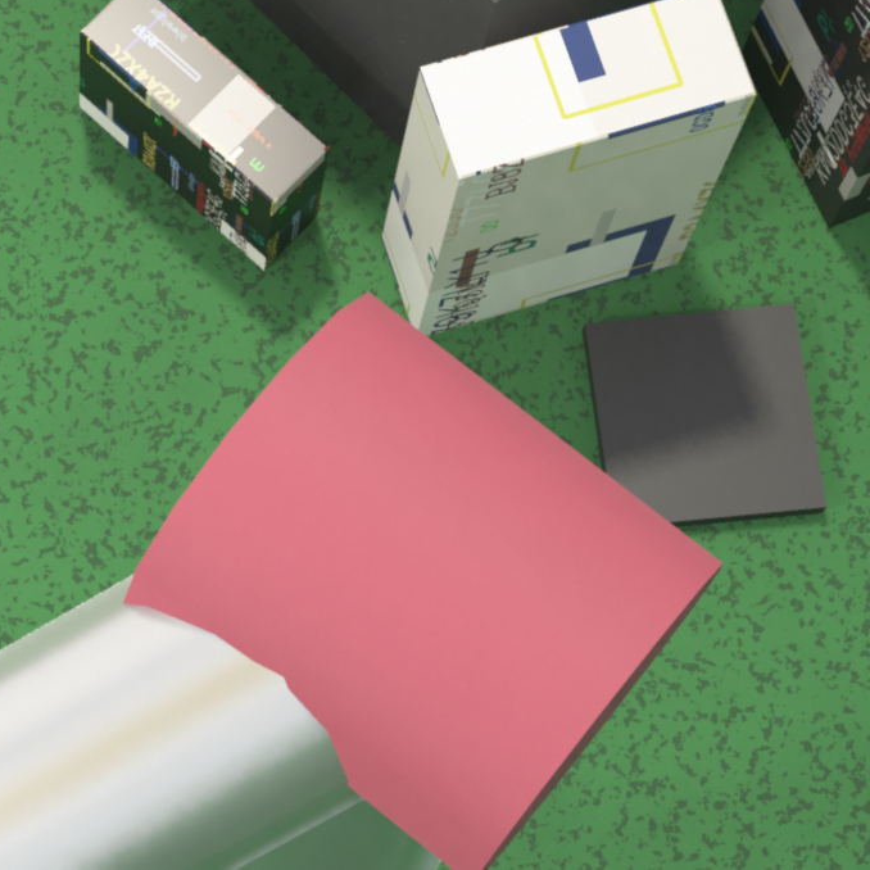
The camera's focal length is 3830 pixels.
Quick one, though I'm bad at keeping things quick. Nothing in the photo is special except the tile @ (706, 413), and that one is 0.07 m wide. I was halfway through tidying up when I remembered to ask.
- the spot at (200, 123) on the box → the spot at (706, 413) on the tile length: 0.19 m.
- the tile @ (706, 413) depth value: 1.24 m.
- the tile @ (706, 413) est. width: 0.07 m.
